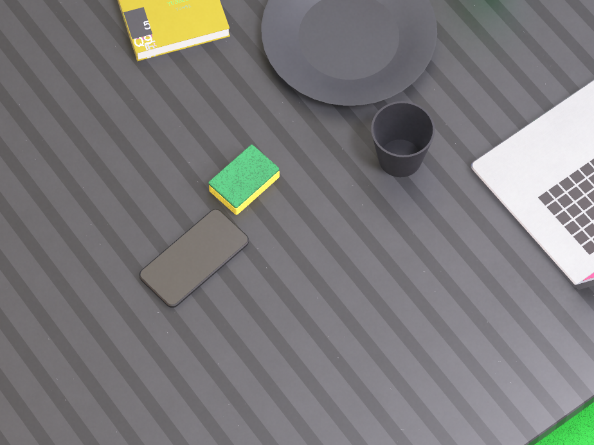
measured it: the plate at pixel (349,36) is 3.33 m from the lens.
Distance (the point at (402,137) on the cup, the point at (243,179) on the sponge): 0.27 m.
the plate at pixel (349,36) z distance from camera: 3.33 m.
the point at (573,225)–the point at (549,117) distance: 0.2 m.
